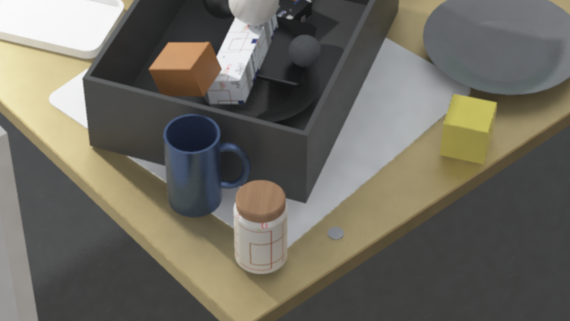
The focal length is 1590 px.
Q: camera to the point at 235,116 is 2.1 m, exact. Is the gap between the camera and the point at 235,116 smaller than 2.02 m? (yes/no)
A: no
